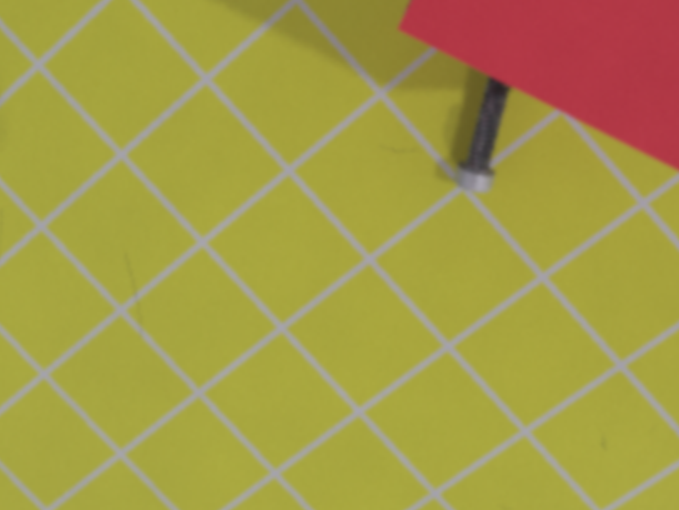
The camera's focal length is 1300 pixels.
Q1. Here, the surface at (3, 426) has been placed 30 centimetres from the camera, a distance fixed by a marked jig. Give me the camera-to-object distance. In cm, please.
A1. 30 centimetres.

